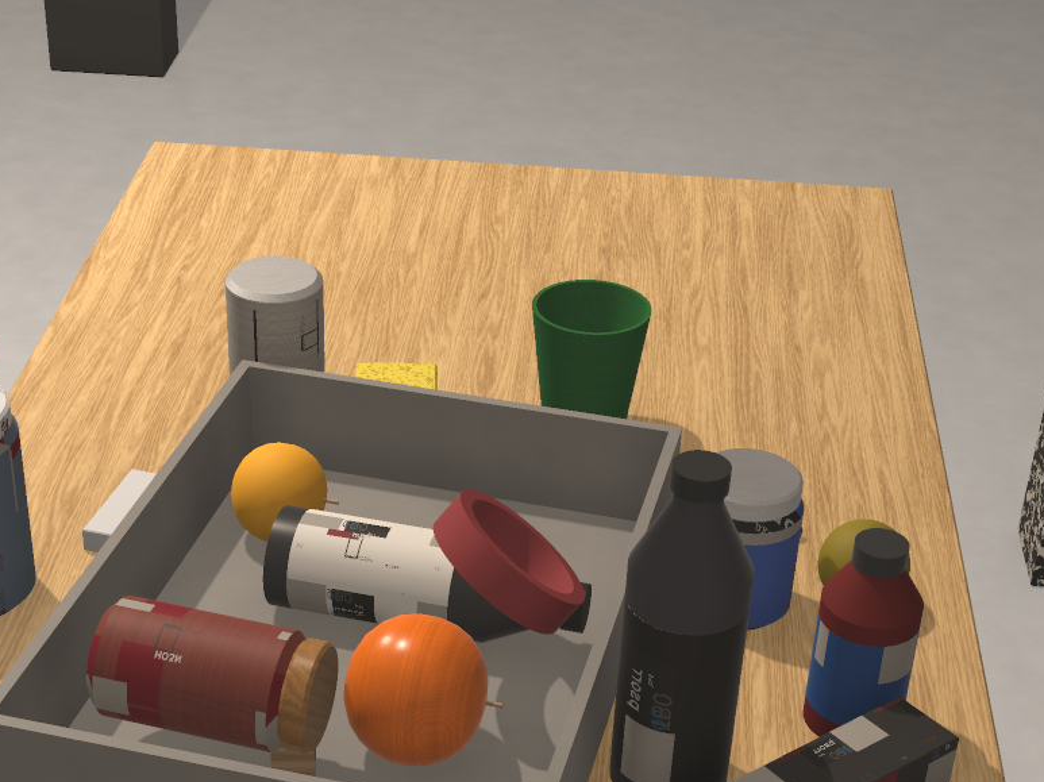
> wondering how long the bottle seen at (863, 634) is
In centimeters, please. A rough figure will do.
11 centimetres
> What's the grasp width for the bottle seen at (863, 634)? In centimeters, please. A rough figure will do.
6 centimetres
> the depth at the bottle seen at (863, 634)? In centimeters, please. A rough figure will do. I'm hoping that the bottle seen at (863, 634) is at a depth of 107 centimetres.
110 centimetres
